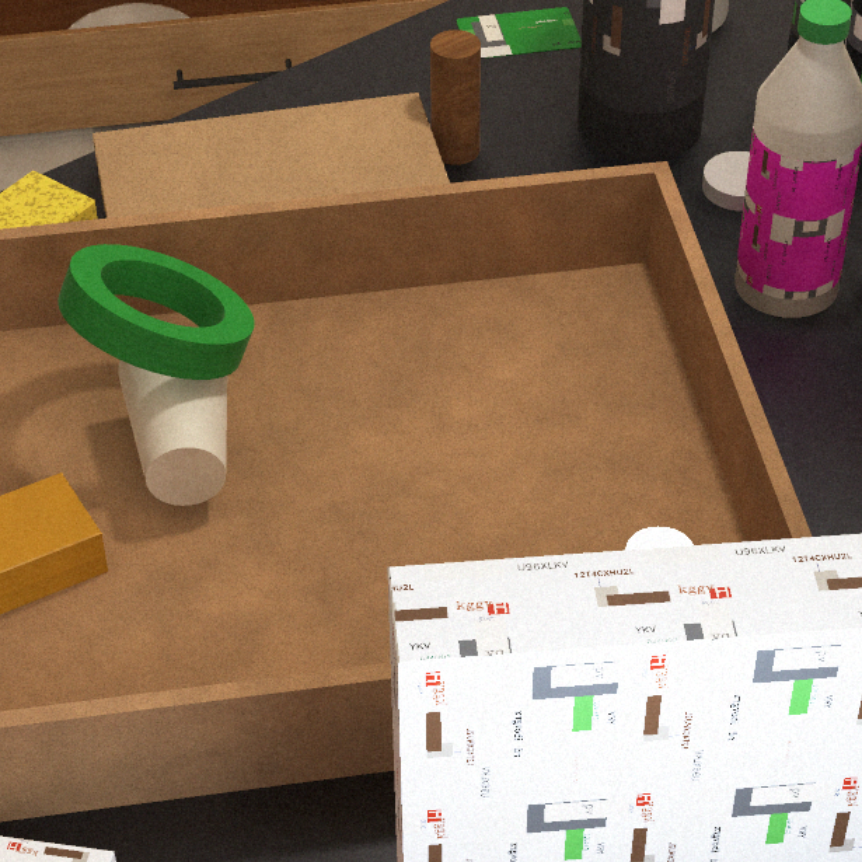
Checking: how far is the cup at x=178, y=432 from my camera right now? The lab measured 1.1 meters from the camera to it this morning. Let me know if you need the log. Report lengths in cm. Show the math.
Distance = 110.0 cm, as given
Answer: 110.0 cm
